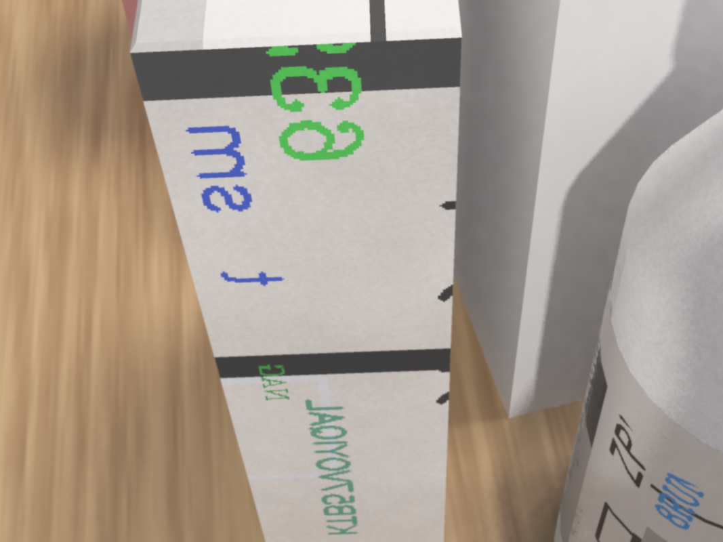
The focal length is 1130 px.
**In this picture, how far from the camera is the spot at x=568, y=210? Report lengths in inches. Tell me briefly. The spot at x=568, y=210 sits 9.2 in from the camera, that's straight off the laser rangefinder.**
The spot at x=568, y=210 sits 9.2 in from the camera.

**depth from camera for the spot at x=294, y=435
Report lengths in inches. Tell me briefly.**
Seen from the camera, the spot at x=294, y=435 lies at a depth of 8.4 in.

